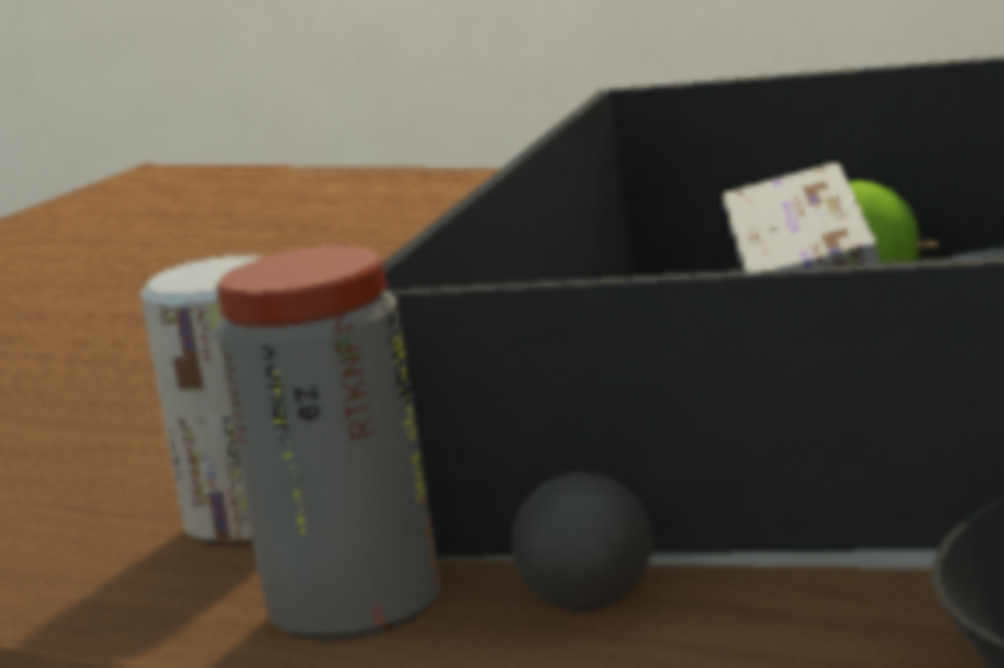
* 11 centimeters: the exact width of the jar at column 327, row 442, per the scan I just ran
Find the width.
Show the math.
Real size ≈ 11.0 cm (your figure)
So the width is 11.0 cm.
